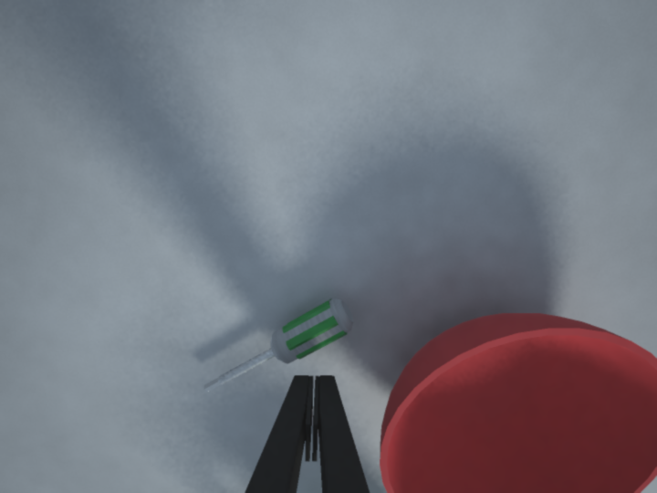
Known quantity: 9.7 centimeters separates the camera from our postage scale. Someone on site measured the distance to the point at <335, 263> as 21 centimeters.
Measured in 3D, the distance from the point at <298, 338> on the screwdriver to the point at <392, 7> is 19.8 centimeters.
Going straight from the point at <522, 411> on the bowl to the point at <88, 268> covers 34 centimeters.
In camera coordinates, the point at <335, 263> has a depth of 21 centimeters.
